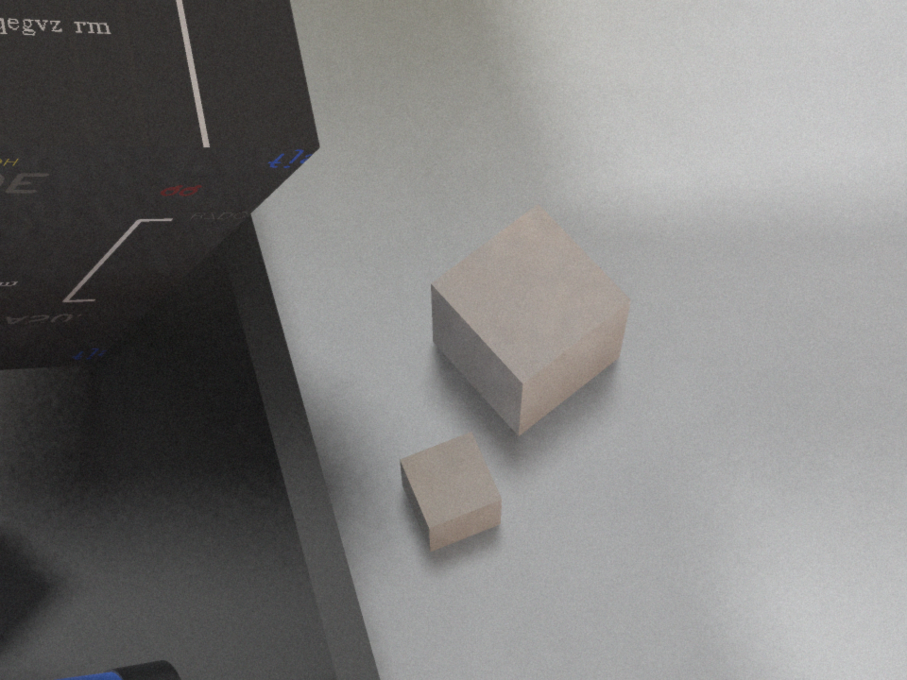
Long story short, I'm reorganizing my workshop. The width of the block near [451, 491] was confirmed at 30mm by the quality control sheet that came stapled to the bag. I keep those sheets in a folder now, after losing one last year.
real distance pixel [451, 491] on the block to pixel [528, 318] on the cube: 66mm
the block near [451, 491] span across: 30mm
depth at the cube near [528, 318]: 609mm
